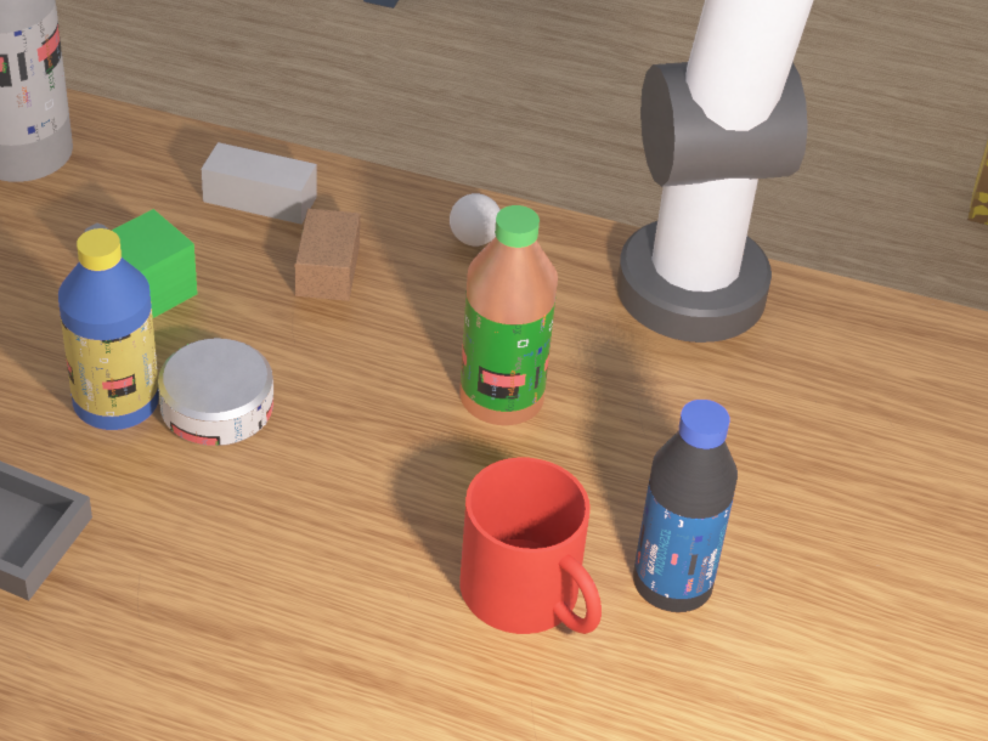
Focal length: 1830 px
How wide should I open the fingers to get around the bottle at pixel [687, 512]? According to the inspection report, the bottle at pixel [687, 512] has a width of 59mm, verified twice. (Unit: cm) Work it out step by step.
Actual span ≈ 5.9 cm, as given
There's nothing to calculate: the width is 5.9 cm.
